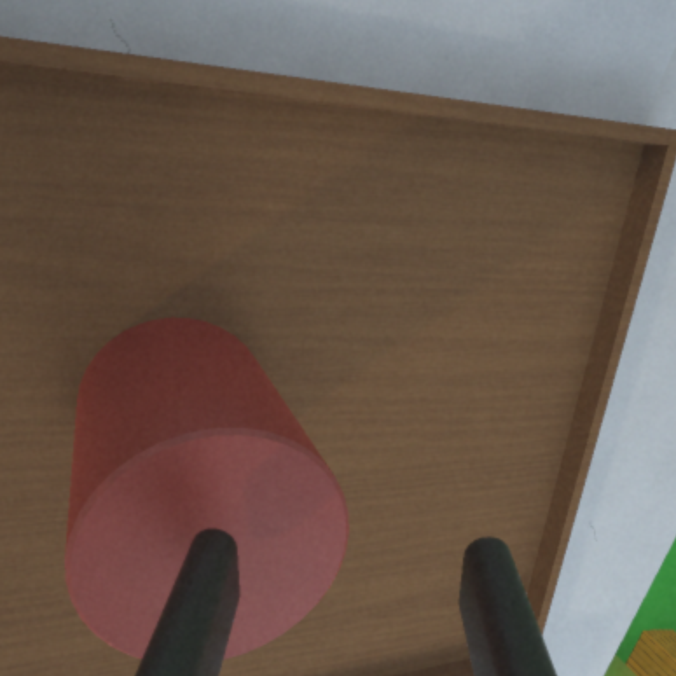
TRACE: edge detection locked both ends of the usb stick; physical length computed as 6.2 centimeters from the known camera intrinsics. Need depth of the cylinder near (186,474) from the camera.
11.1 centimeters.
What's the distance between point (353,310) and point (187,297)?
Approximately 5.3 centimeters.
